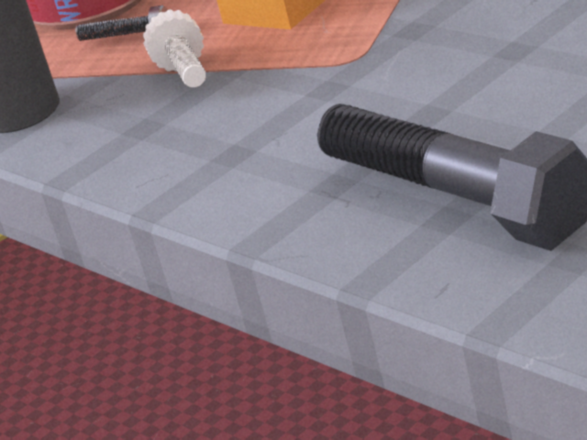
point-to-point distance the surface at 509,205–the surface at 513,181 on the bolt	6 millimeters.
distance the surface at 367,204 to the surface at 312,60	98 millimeters.
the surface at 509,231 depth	427 millimeters.
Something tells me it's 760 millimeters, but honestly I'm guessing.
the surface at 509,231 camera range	427 millimeters.
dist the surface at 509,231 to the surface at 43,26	251 millimeters.
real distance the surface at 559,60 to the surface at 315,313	126 millimeters.
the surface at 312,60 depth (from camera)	547 millimeters.
